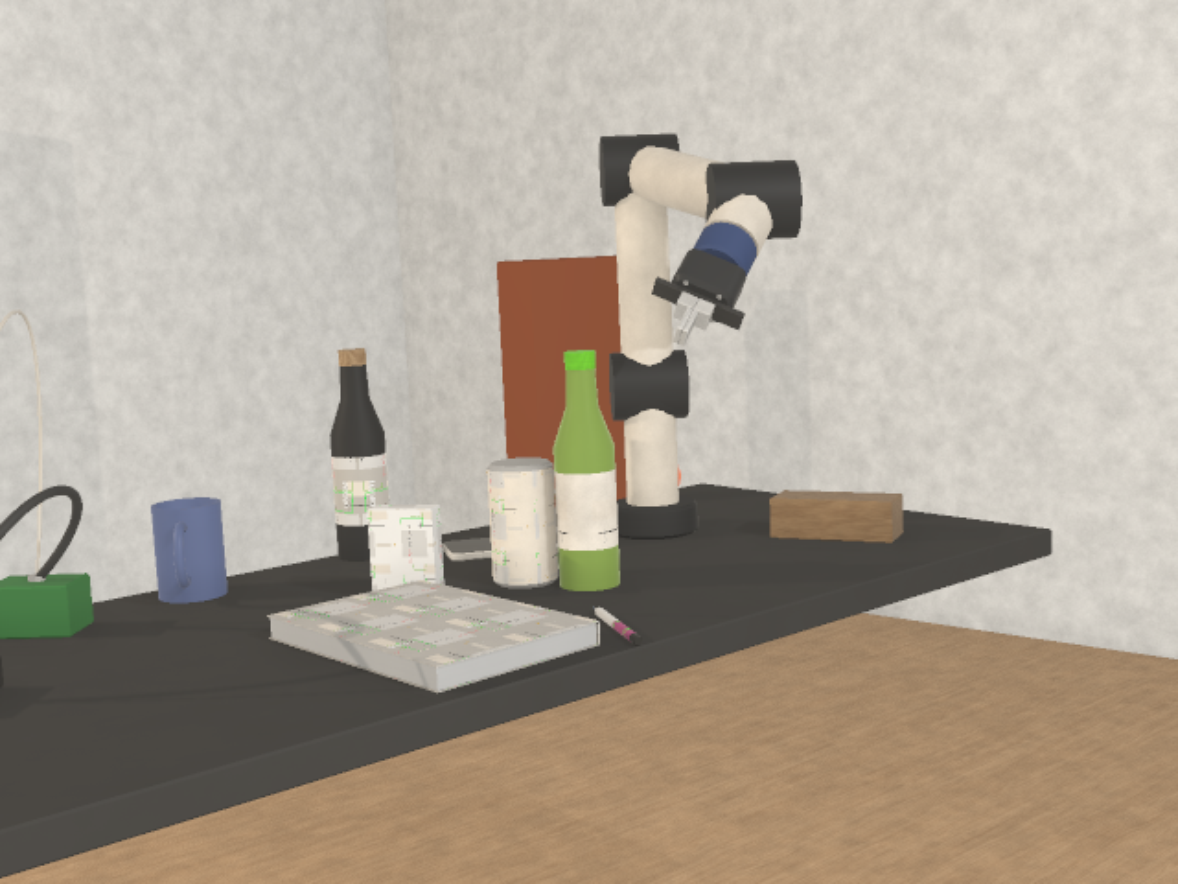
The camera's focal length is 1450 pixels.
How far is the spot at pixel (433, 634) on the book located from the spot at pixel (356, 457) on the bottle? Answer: about 0.429 m
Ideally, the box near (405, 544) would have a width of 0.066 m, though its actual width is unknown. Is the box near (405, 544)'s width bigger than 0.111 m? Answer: nope
